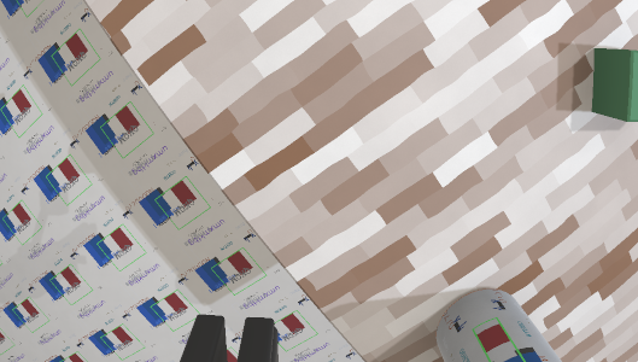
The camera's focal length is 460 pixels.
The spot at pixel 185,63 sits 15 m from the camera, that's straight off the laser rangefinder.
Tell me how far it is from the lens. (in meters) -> That 15 m doesn't fit this picture. I'd estimate 0.259 m.
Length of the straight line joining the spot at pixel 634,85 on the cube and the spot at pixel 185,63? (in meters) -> 0.273 m
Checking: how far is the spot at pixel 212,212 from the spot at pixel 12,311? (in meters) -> 0.858 m
